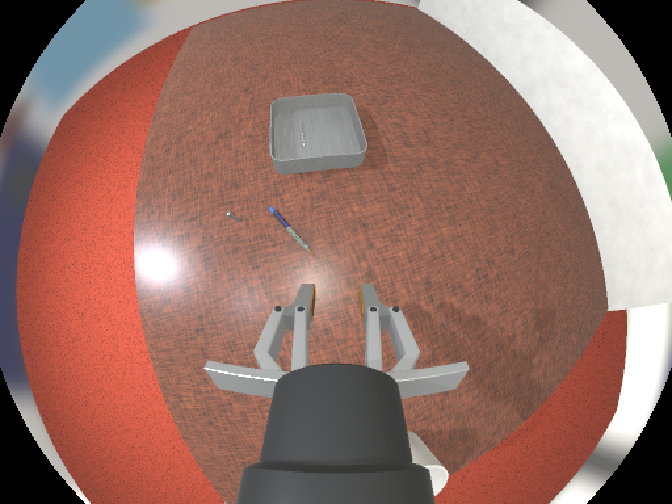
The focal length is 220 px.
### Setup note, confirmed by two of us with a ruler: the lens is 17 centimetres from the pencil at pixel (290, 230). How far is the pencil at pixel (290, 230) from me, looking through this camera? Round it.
From what you told me, 17 centimetres.

